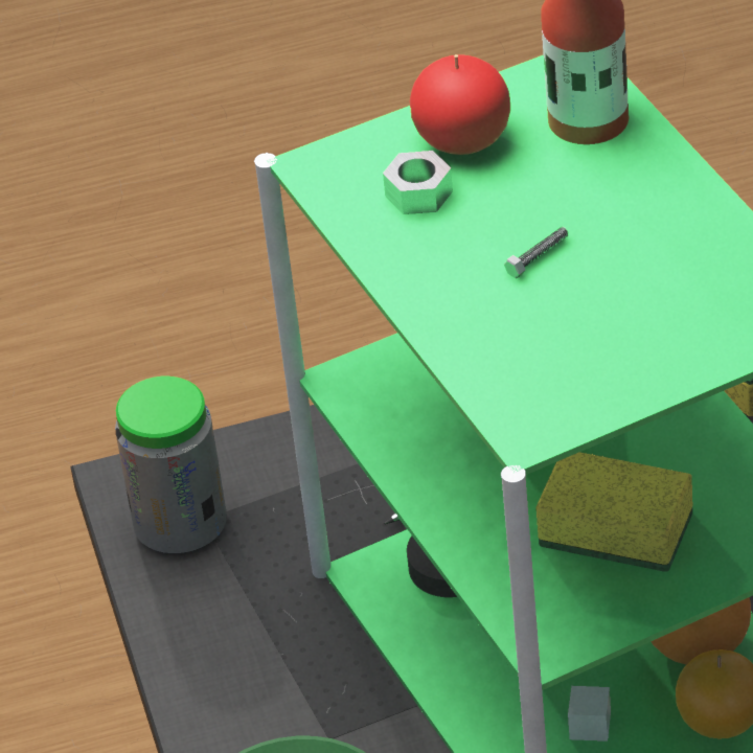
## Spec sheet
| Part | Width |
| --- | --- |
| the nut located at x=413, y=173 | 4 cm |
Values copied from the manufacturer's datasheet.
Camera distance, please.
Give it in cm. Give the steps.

Real span ≈ 4.0 cm (from the question)
Opposite edges: (383, 185), (451, 179)
Span in pixels = sqrt((451 - 383)^2 + (185 - 179)^2) = 68 px
Focal length ≈ 3520 px
Depth = focal length * real span / span in pixels = 3520 * 4.0 / 68 = 207.1 cm
